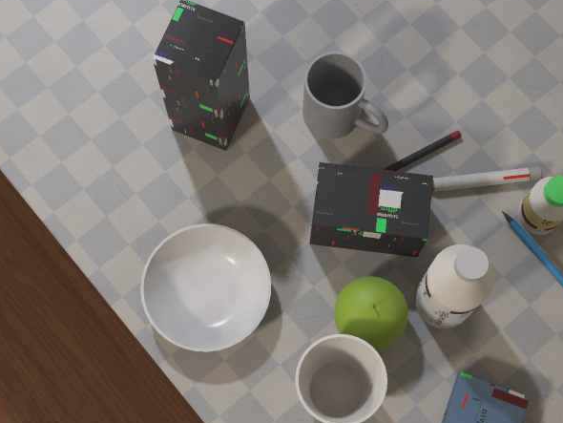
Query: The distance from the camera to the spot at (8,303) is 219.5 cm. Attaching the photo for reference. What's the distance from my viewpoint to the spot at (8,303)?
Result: I'll go with the given 219.5 cm.
